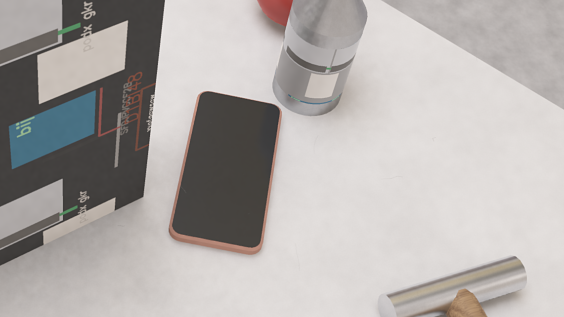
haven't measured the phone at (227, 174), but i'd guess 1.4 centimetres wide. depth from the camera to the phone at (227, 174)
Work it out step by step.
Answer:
True size ≈ 7.0 cm
Opposite edges: (182, 163), (272, 181)
Apparent size = √((272 - 182)² + (181 - 163)²) = 92 px
Focal length ≈ 1000 px
Depth = focal length × true size / apparent size = 1000 × 7.0 / 92 = 76.1 cm
